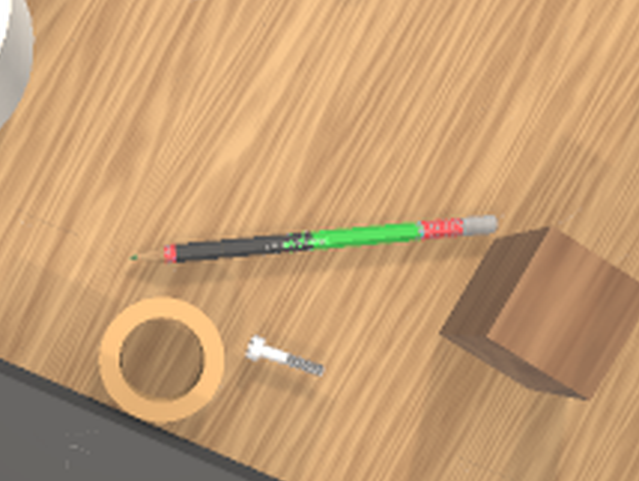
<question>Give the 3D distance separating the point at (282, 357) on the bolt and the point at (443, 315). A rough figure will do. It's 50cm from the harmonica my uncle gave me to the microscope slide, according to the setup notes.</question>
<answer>Taking depth into account, the point at (282, 357) on the bolt and the point at (443, 315) are 7cm apart.</answer>
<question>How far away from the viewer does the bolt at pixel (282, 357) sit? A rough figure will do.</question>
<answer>Along the camera's viewing axis, the bolt at pixel (282, 357) is 30cm out.</answer>
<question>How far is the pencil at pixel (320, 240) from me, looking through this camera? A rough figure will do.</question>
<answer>The camera depth at the pencil at pixel (320, 240) is 31cm.</answer>
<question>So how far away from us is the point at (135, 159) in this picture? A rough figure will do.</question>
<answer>The point at (135, 159) has a depth from the camera of 30cm.</answer>
